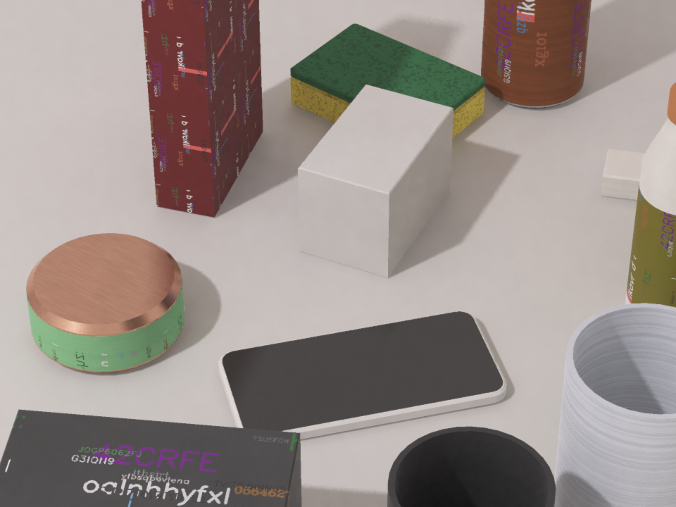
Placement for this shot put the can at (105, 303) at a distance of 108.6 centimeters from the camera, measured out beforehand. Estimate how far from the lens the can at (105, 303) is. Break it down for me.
Depth ≈ 108.6 cm (from the question)
There's nothing to calculate: the depth is 108.6 cm.
